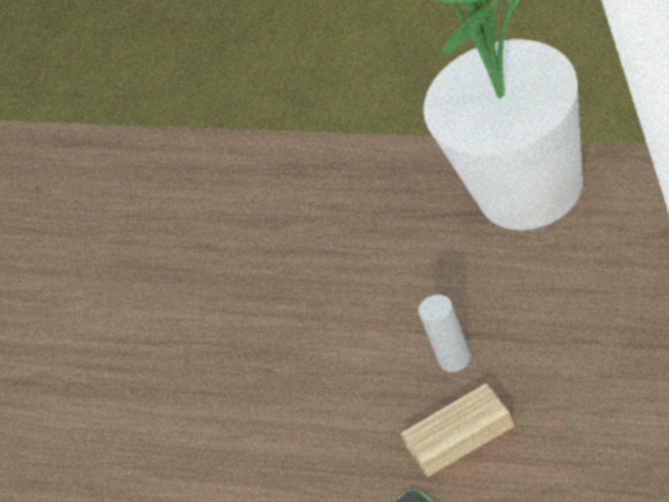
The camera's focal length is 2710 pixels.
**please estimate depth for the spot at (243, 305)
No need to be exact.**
242 cm.

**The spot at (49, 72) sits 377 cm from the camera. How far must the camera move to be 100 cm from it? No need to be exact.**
277 cm.

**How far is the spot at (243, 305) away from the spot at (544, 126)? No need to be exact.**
33 cm.

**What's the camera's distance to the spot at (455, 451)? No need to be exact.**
225 cm.

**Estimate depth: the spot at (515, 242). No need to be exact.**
240 cm.

